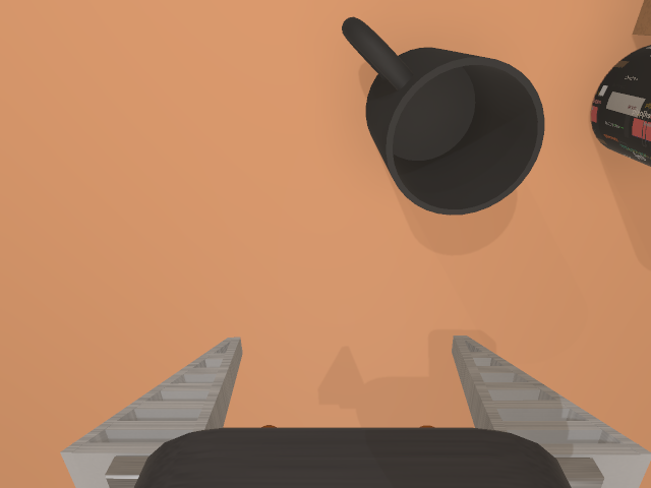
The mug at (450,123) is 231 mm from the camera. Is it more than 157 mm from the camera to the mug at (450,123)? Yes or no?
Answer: Yes
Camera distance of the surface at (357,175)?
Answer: 247 mm
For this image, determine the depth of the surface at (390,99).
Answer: 173 mm
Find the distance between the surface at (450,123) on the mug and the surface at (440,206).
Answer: 75 mm
